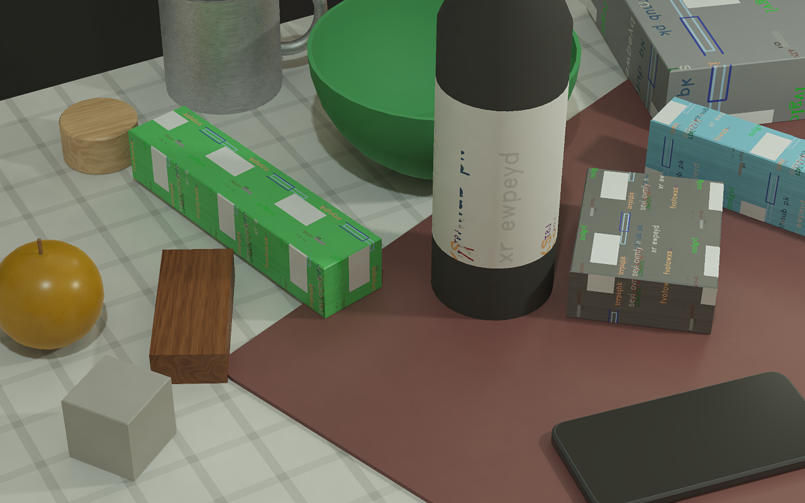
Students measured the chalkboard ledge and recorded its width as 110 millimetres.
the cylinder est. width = 45 millimetres
